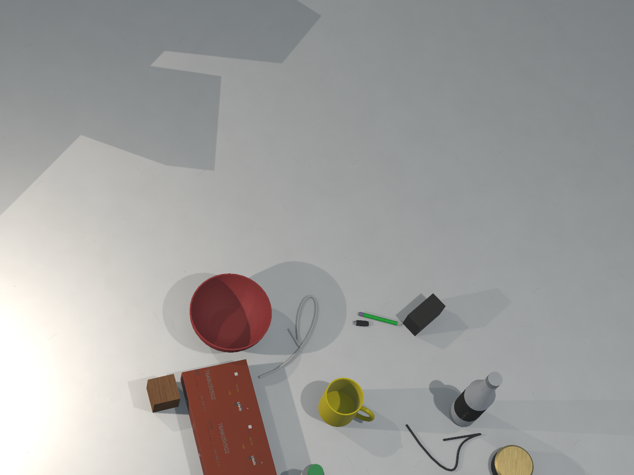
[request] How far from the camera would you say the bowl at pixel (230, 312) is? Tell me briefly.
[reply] The camera is separated from the bowl at pixel (230, 312) by 2.62 m.
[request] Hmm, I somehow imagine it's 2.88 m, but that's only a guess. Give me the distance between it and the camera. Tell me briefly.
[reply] Along the camera's viewing axis, the bowl at pixel (230, 312) is 2.62 m out.
